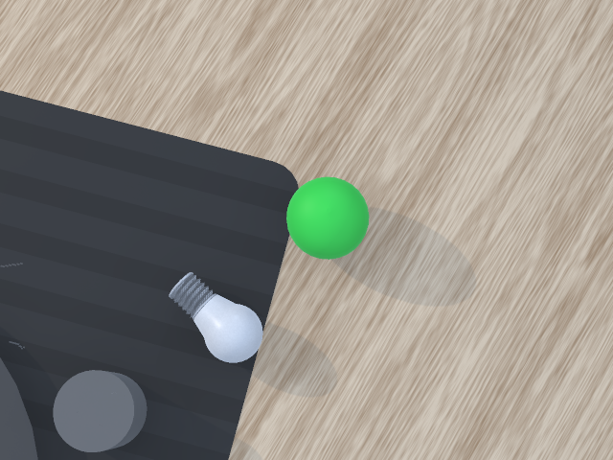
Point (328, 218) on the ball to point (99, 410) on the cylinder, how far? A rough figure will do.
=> roughly 14 centimeters
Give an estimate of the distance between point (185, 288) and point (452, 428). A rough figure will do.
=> roughly 15 centimeters
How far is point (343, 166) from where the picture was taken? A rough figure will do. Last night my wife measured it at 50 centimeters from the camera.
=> 50 centimeters
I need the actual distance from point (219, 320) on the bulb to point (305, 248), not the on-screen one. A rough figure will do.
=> roughly 5 centimeters
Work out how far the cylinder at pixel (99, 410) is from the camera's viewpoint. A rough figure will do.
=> roughly 44 centimeters
